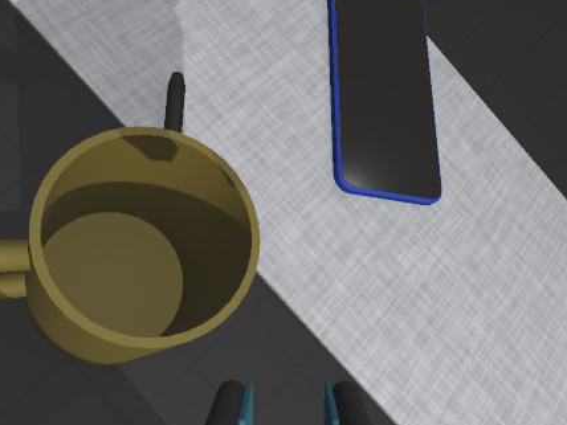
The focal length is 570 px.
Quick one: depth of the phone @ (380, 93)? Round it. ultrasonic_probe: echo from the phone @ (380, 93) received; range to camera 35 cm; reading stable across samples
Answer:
35 cm
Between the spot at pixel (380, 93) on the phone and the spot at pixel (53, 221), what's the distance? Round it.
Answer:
21 cm
